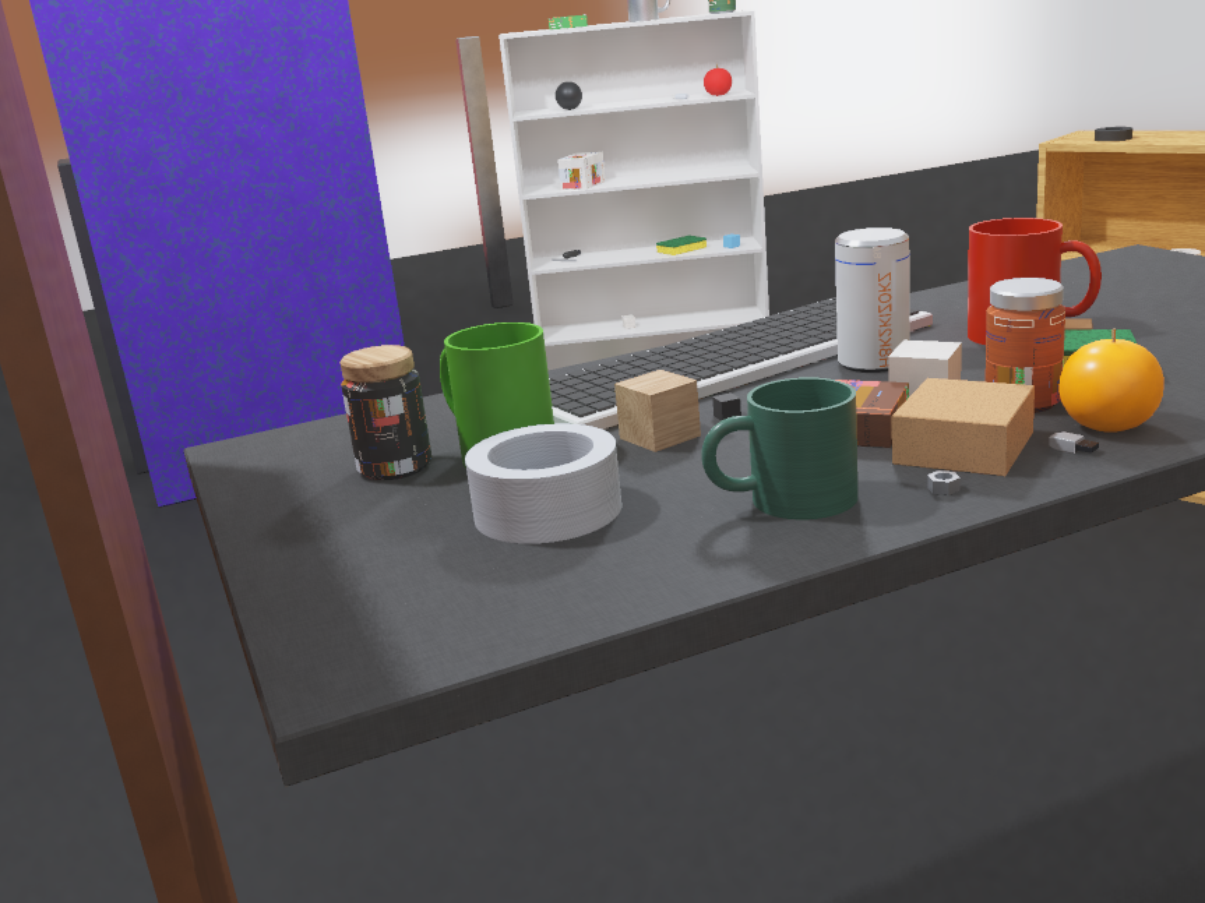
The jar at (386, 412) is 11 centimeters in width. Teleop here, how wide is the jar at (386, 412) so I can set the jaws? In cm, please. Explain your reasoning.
Physical size ≈ 11.0 cm, as given
Answer: 11.0 cm
